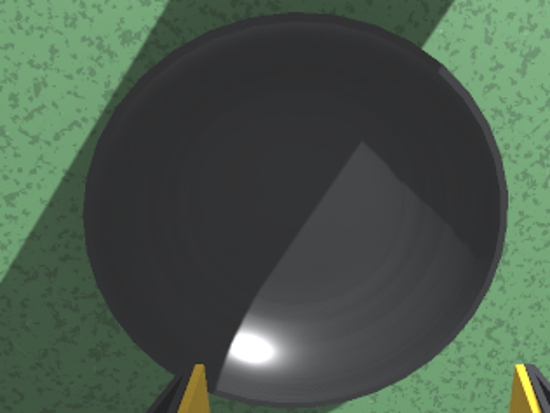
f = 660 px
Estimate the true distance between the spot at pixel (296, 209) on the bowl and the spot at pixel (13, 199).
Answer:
about 115 millimeters
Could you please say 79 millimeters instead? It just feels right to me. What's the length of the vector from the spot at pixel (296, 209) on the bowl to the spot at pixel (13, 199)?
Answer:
about 115 millimeters
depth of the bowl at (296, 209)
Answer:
about 283 millimeters
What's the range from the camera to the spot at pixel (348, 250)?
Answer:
about 290 millimeters
